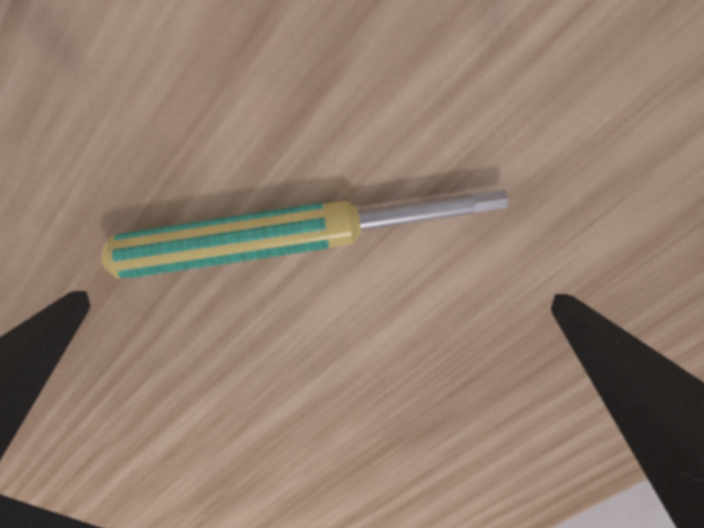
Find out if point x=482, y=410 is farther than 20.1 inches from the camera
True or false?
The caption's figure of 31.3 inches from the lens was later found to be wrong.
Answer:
False.
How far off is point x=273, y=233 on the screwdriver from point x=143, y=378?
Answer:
3.6 inches.
